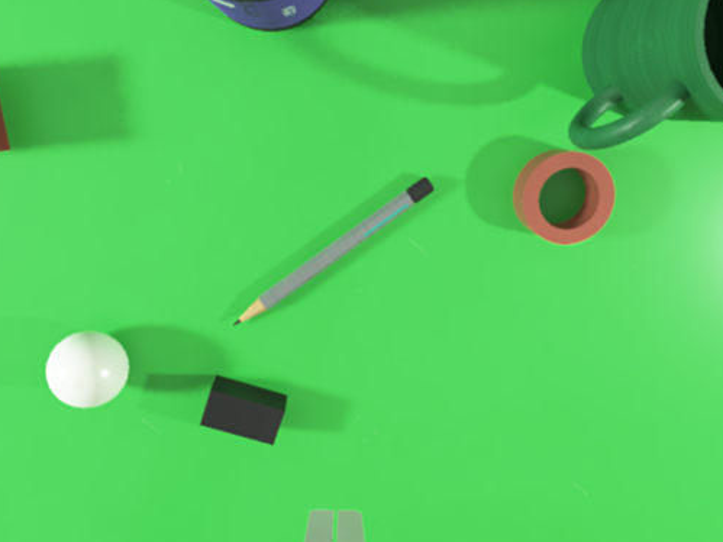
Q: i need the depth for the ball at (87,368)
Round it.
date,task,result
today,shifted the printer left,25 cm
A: Estimated at 32 cm.
